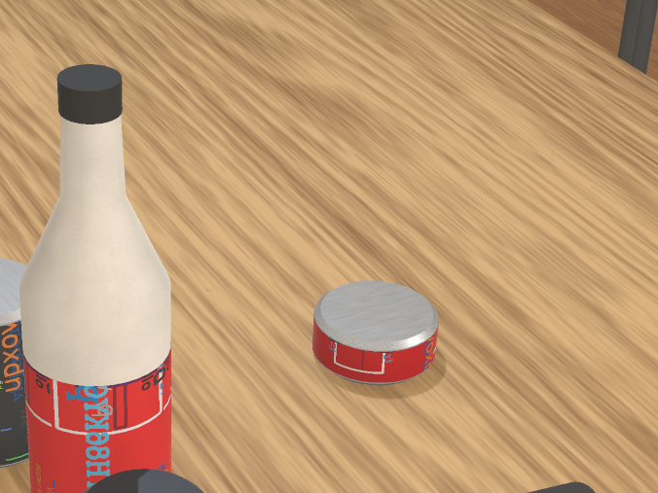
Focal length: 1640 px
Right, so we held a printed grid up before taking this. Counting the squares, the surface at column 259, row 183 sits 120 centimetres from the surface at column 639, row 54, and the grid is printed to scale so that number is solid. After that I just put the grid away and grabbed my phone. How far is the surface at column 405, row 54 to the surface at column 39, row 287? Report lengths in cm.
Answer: I get 72.6 centimetres.
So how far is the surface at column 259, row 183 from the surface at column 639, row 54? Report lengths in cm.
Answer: I'll go with the given 120 centimetres.
